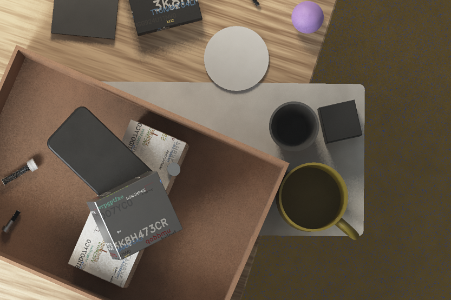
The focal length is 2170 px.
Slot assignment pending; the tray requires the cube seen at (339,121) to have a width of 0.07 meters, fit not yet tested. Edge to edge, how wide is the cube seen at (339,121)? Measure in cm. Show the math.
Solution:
Depth ≈ 284.4 cm
Endpoints: (321, 125), (357, 117)
Apparent size = √((357 − 321)² + (125 − 117)²) = 37 px
Actual size = depth × apparent size / focal length = 284.4 × 37 / 2170 = 4.8 cm
